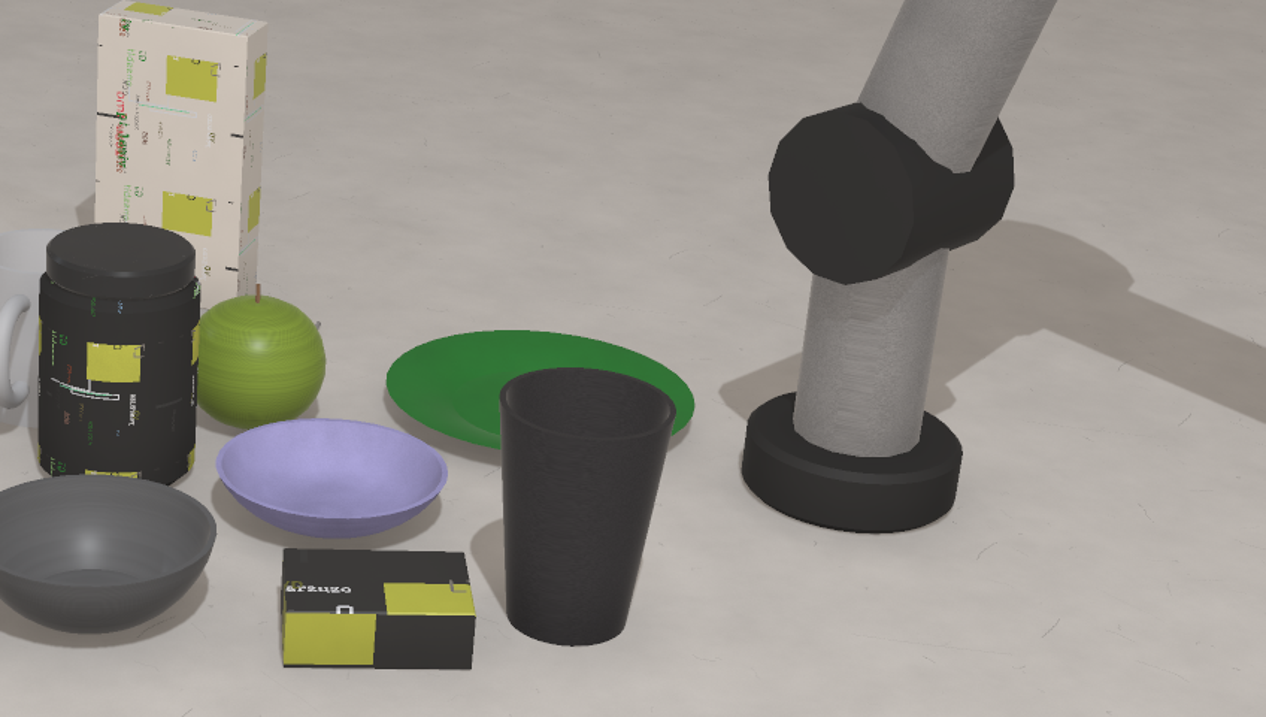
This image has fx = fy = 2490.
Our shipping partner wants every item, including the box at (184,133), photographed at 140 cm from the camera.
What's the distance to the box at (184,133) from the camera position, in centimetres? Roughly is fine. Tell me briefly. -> Close to 148 cm.
